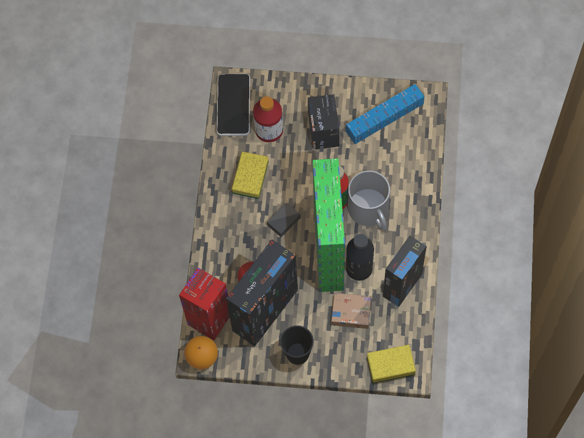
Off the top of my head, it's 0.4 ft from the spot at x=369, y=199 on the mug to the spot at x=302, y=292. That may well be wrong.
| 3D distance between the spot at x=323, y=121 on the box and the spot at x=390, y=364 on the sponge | 1.8 ft |
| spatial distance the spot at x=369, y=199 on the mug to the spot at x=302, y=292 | 0.9 ft |
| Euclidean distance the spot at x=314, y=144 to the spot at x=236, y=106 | 0.7 ft |
